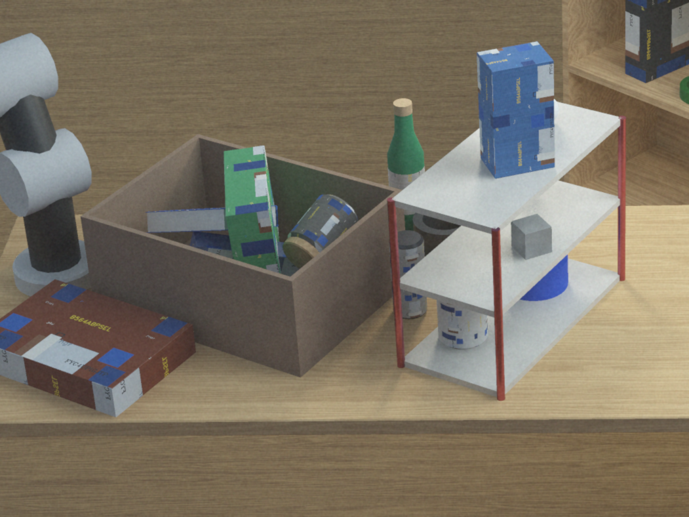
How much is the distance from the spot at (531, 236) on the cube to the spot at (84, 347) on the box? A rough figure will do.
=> 0.7 m
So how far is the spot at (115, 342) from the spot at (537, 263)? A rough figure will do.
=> 0.6 m
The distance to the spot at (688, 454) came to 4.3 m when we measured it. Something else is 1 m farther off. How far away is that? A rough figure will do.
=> 5.3 m
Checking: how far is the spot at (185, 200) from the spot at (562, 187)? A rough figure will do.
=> 0.6 m
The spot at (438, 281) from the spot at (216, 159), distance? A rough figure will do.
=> 0.6 m
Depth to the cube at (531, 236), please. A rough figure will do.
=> 3.1 m
